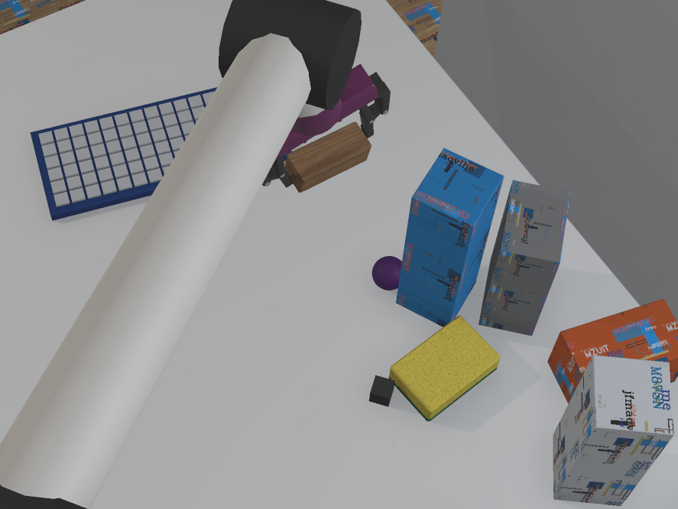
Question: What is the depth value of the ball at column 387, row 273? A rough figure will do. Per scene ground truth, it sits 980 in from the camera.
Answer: Roughly 51 in. The 980 in figure must have the wrong number or unit.

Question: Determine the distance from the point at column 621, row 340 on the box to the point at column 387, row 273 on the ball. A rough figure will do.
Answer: 11 in

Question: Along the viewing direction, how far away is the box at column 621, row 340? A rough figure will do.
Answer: 48 in

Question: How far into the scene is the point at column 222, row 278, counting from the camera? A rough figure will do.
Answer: 52 in

